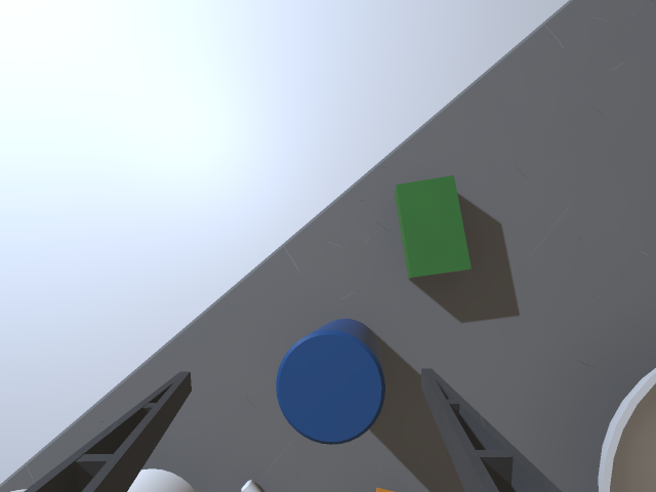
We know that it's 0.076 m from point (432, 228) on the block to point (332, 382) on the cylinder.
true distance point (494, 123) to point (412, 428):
0.133 m.
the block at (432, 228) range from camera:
0.155 m.
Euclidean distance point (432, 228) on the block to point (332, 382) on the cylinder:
0.076 m.
